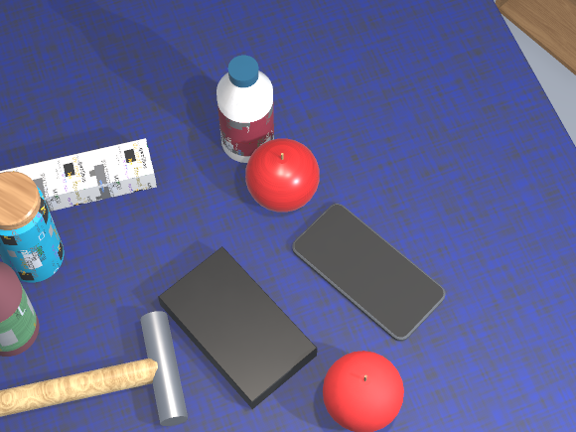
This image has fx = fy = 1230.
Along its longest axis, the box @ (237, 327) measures 15 cm.
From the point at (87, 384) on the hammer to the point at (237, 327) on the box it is 16 cm.
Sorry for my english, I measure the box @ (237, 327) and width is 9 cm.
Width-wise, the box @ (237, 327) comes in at 9 cm.
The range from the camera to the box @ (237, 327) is 126 cm.
